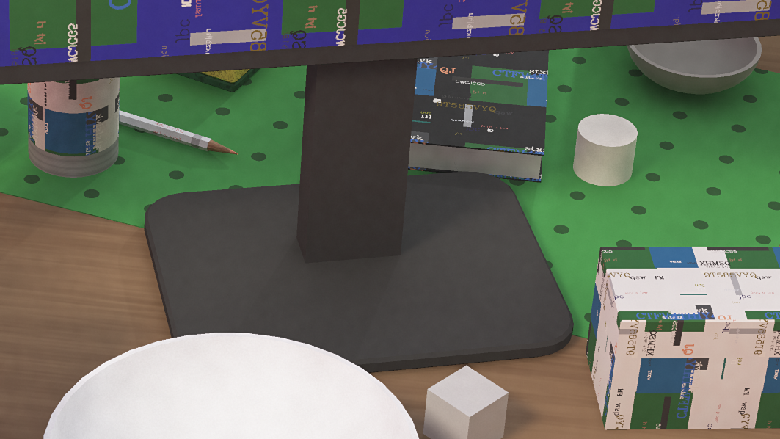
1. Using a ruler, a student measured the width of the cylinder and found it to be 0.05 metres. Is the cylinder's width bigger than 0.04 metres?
yes
